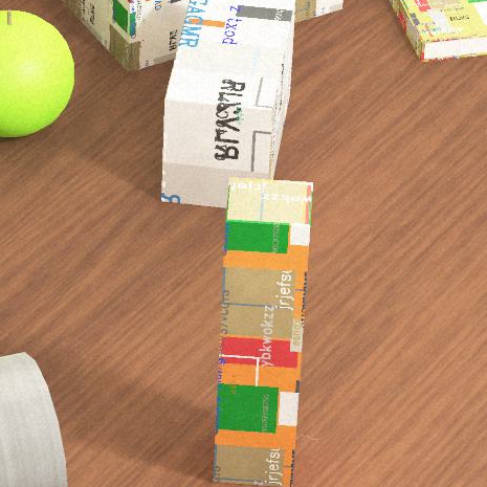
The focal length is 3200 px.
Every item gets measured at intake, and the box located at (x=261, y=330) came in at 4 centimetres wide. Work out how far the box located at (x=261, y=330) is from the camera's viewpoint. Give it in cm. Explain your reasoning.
True span = 4.0 cm, as given
Edge pixels: (220, 329), (301, 335)
Apparent span = √((301 − 220)² + (335 − 329)²) = 81 px
Depth = focal length × true span ÷ apparent span = 3200 × 4.0 ÷ 81 = 158.0 cm
